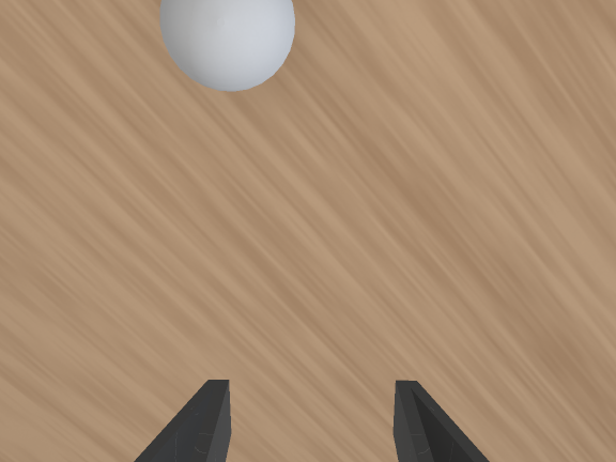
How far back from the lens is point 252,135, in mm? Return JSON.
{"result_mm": 204}
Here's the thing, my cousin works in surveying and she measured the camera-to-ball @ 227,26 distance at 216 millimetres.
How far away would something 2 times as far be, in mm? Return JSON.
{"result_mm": 432}
